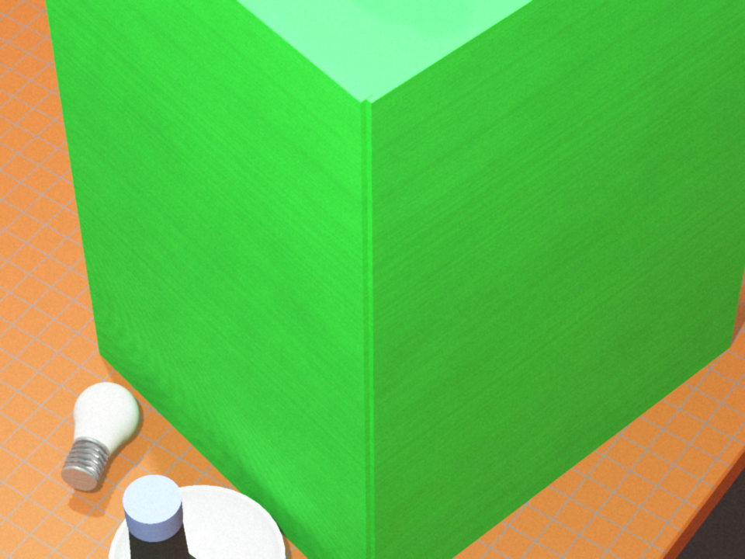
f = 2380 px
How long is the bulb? 0.07m
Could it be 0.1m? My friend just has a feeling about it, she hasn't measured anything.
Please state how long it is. 0.07m
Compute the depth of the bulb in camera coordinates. 1.57m
